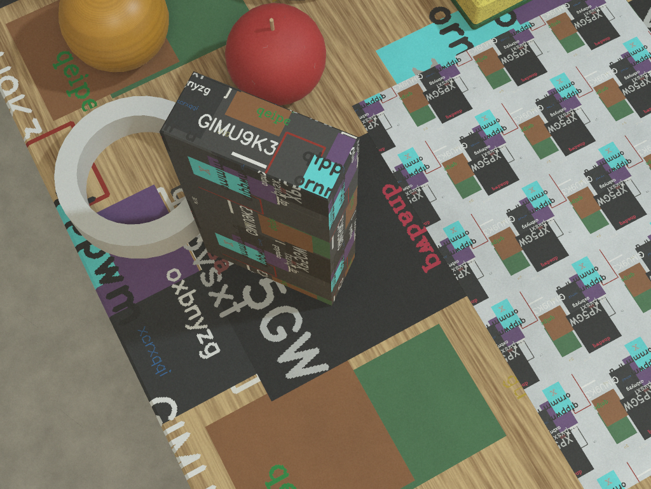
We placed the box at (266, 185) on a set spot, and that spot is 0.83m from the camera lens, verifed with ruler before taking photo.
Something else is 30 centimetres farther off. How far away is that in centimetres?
Going by the figure you gave, it's 113 centimetres.
